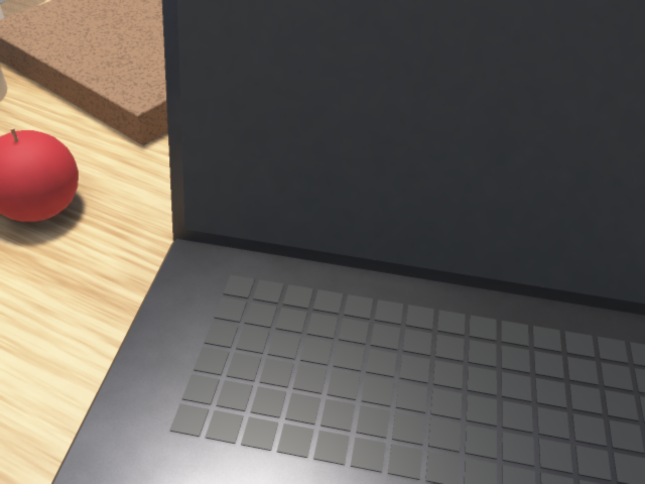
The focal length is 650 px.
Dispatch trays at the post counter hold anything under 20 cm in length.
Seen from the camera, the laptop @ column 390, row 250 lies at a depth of 41 cm.
